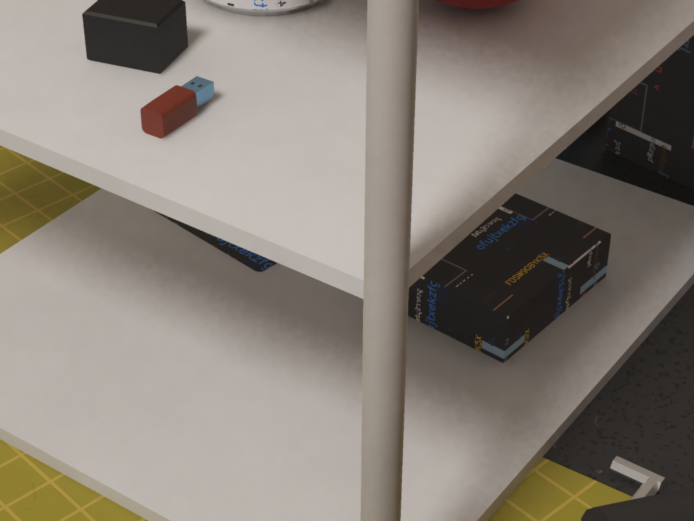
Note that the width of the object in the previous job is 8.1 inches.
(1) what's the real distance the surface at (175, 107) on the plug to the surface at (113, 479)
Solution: 6.9 inches
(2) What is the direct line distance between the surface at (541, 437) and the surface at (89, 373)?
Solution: 8.2 inches
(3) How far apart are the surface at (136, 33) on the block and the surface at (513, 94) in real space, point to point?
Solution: 5.8 inches
